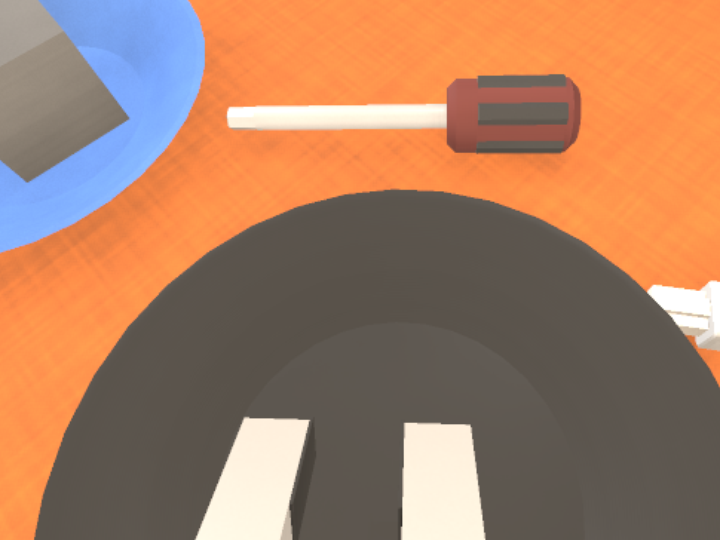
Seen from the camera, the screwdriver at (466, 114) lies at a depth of 17.6 cm.
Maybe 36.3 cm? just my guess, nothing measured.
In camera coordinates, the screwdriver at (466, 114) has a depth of 17.6 cm.
